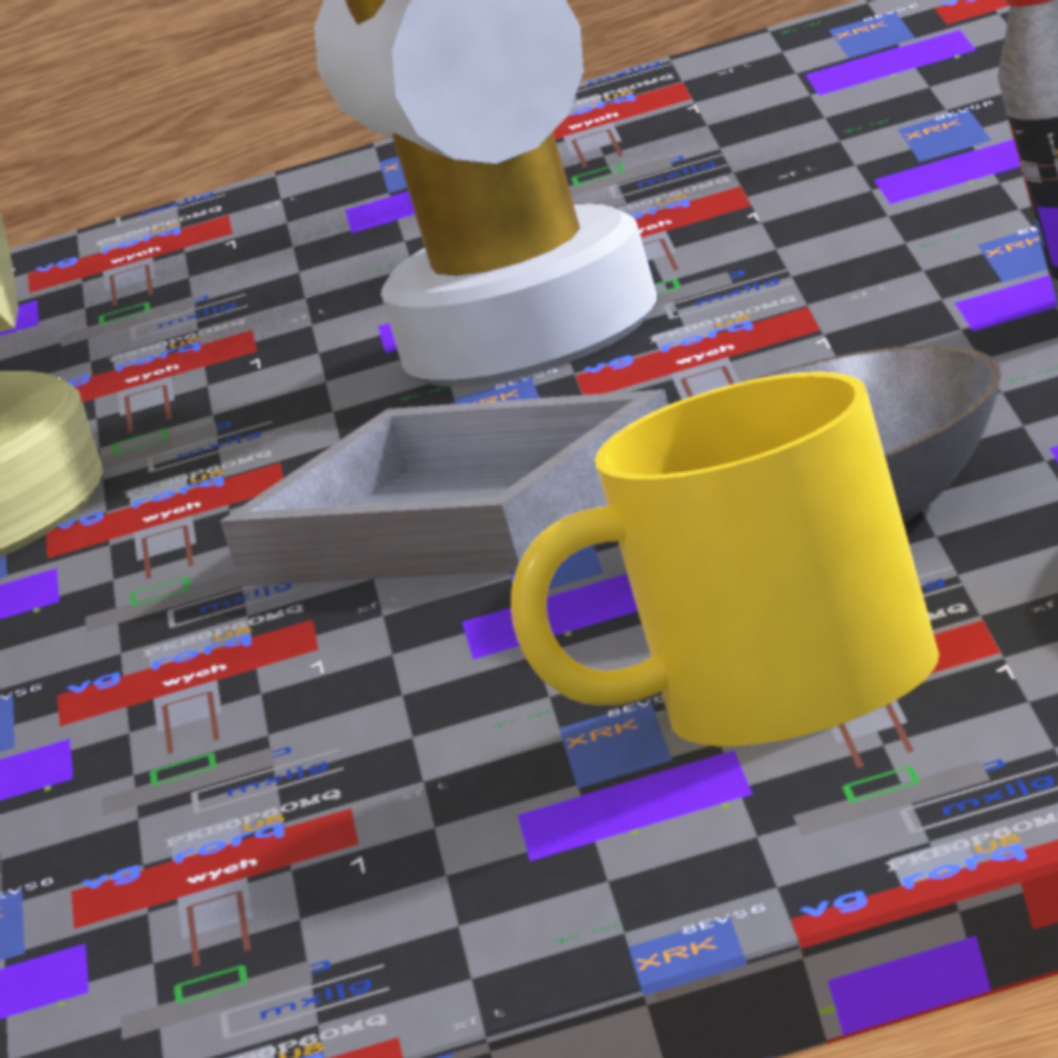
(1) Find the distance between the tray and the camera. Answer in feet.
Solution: Close to 6.8 ft.
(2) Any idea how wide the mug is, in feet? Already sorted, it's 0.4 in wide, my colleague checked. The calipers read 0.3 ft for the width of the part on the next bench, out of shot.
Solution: It looks closer to 0.4 ft, so I'd double-check that 0.4 in.
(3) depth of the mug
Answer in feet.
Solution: About 5.8 ft.
